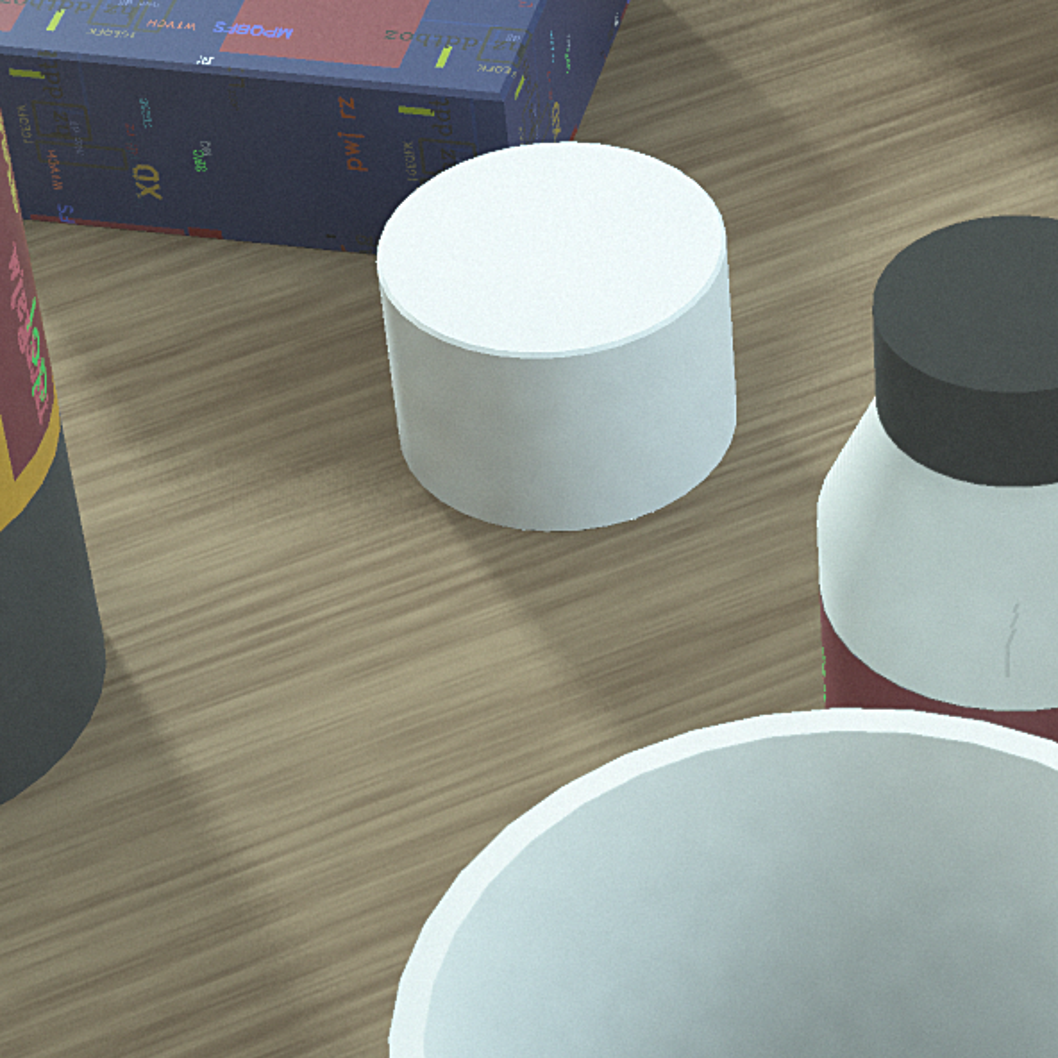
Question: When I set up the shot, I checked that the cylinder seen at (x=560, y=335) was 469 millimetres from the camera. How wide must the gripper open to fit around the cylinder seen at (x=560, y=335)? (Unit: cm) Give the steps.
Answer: Depth = 46.9 cm, as given
Endpoints: (388, 347), (730, 326)
Apparent size = sqrt((730 - 388)**2 + (347 - 326)**2) = 343 px
Focal length ~ 4440 px
Physical size = depth * apparent size / focal length = 46.9 * 343 / 4440 = 3.6 cm
